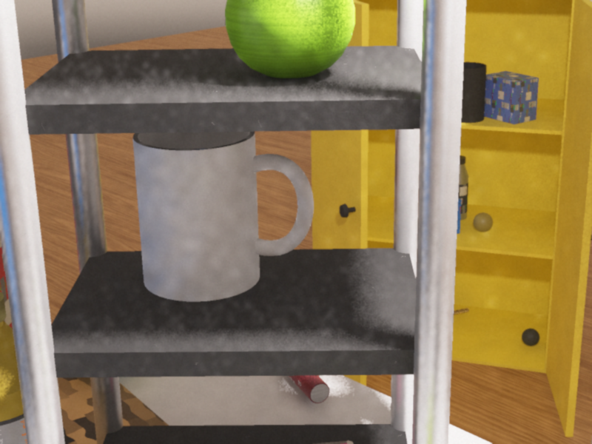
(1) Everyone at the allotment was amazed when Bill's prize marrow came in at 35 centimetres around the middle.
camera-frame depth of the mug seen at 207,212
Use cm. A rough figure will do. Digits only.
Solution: 59
